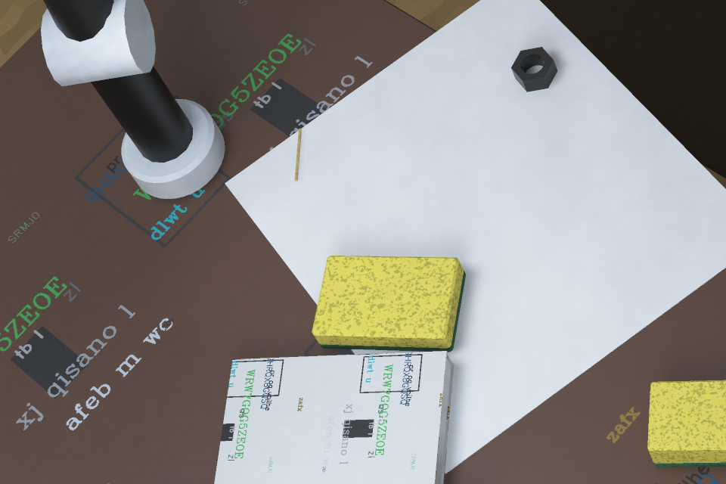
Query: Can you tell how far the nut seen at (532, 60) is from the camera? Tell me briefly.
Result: Depth: 1.69 m.
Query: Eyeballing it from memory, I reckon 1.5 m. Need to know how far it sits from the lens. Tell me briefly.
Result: The nut seen at (532, 60) sits about 1.69 m away.
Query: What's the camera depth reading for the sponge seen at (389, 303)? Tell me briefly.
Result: Roughly 1.59 m.
